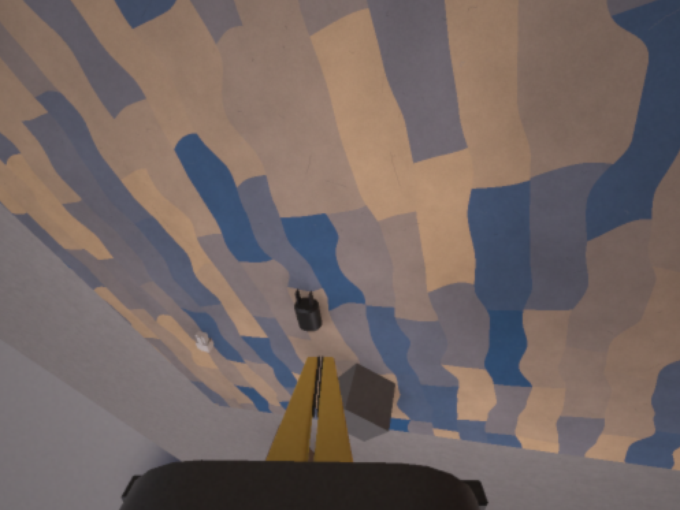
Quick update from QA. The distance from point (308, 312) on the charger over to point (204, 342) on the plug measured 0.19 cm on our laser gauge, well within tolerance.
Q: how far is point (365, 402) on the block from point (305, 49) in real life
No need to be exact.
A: 0.31 meters.
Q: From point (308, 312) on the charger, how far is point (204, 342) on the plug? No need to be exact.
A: I think there's been a mix-up: it looks like 0.19 meters, not 0.19 cm.
